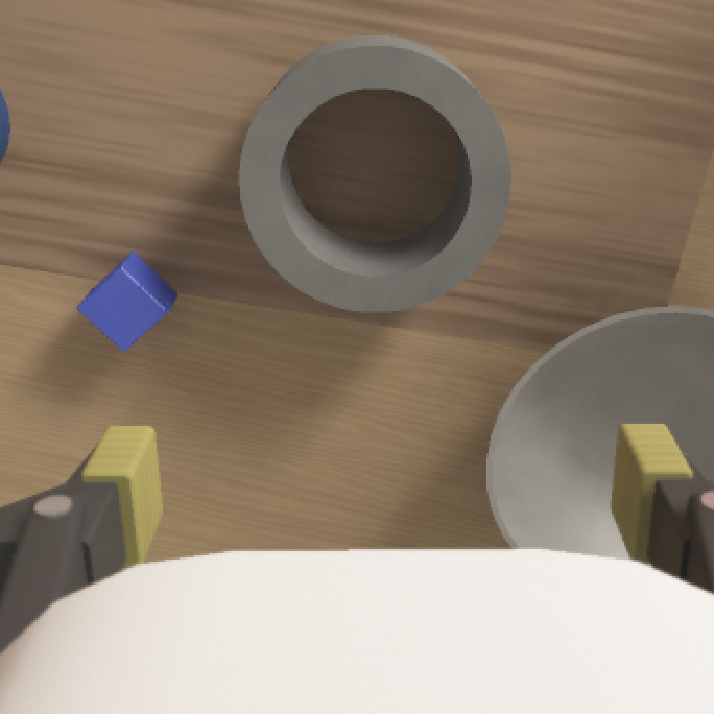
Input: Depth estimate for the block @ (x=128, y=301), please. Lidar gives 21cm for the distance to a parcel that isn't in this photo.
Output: around 42.2cm
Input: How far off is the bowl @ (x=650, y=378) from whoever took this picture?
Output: around 45.7cm
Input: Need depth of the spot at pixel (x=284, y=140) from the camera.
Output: around 37cm
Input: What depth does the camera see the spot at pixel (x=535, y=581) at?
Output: around 8cm
